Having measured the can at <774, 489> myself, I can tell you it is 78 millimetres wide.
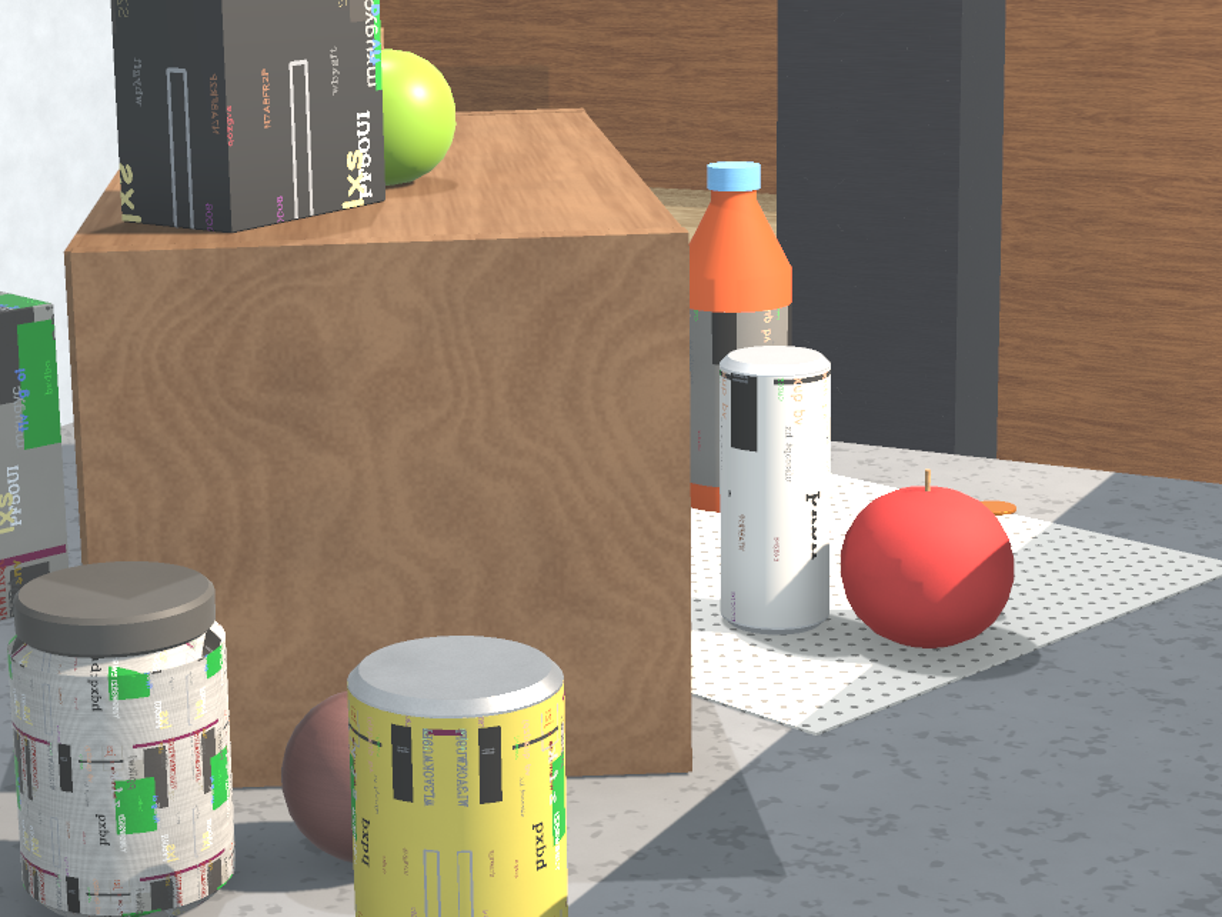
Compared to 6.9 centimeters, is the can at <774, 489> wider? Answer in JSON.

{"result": true}

